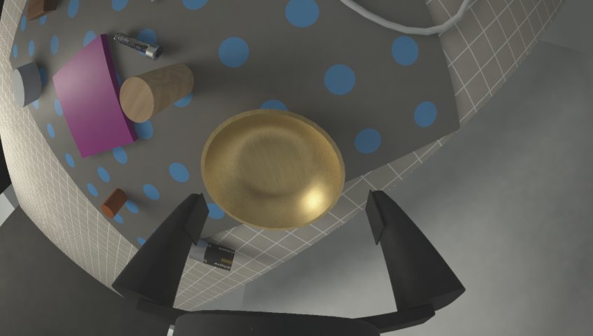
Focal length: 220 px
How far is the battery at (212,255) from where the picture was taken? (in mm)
~216 millimeters

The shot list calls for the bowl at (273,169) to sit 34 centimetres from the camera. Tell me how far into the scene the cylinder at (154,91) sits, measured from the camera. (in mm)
~96 millimeters

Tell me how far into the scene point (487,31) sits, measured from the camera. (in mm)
~106 millimeters

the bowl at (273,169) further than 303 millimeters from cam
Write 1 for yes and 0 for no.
0

